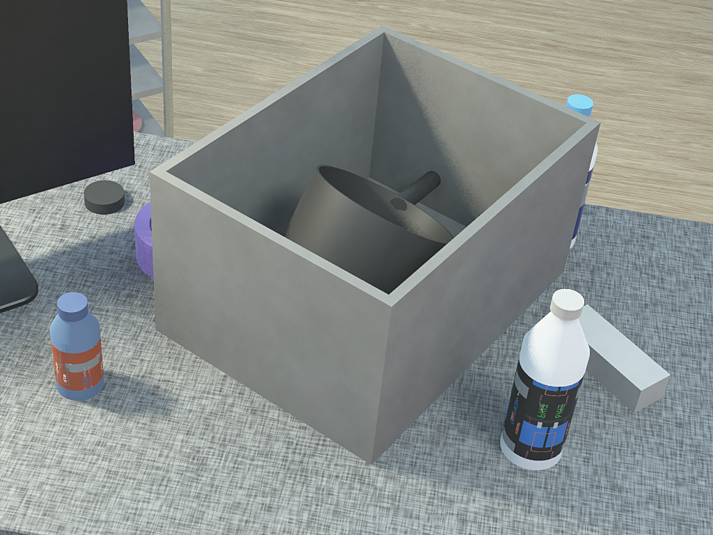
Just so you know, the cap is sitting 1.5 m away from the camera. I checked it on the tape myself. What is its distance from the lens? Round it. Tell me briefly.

The camera is 1.5 m from the cap.

